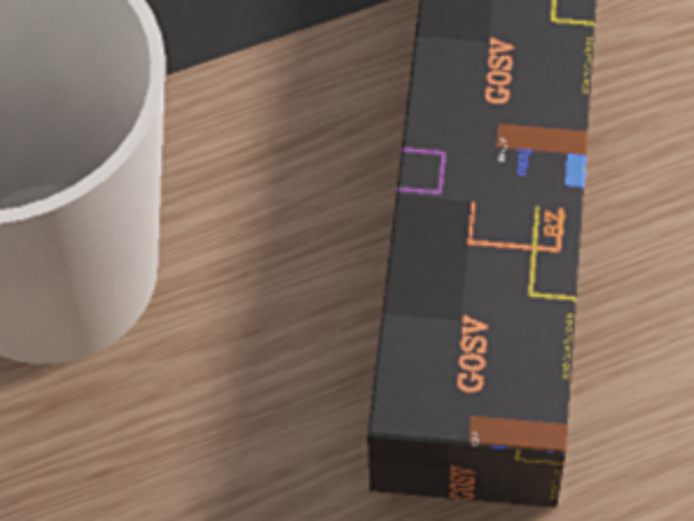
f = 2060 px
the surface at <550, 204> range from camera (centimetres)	50.5
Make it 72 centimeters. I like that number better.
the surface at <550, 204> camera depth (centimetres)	50.5
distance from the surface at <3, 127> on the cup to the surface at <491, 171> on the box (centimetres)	12.4
